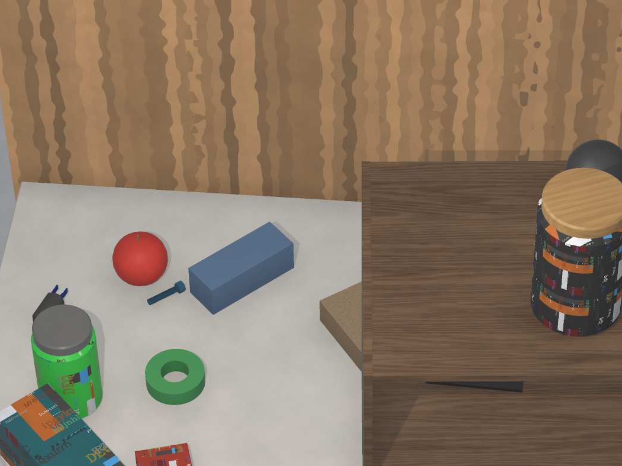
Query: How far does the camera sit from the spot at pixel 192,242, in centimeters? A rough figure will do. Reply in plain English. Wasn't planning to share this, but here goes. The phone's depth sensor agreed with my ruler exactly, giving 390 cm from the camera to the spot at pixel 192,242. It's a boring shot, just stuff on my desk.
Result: It's 390 cm away.
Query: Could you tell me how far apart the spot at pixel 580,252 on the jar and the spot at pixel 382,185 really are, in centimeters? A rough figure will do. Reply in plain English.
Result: 41 cm
